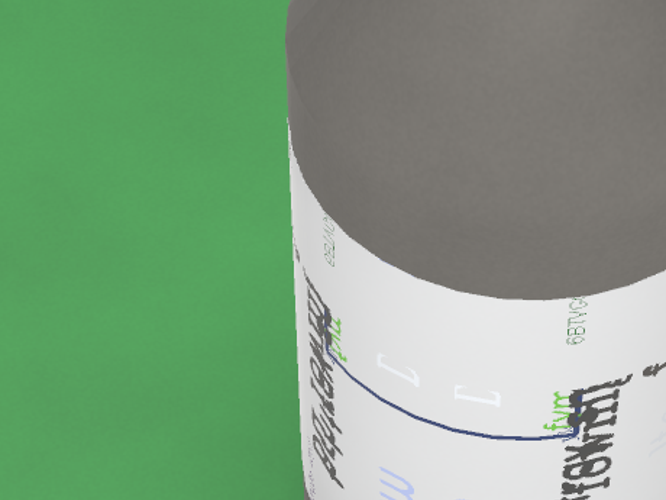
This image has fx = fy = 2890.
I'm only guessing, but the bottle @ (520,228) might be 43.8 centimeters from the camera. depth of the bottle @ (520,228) 36.9 centimeters
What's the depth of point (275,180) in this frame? 52.1 centimeters
